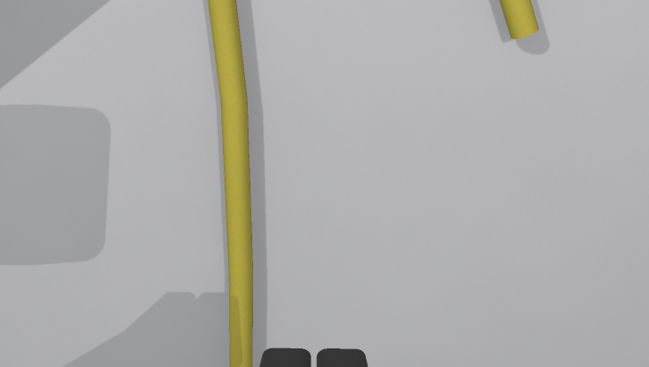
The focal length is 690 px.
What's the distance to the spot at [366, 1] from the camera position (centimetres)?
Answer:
17.4
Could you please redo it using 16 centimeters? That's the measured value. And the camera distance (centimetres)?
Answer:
16
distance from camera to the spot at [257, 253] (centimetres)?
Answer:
18.4
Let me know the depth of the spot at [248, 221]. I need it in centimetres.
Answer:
17.5
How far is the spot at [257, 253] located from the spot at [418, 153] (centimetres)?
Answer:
5
